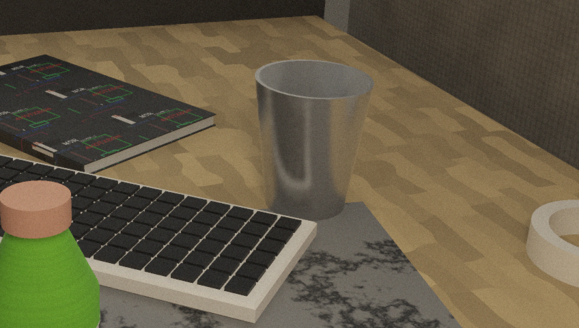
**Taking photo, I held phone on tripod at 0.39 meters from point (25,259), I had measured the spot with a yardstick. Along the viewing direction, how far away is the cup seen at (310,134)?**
around 0.674 meters

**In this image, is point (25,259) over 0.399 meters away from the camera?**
no

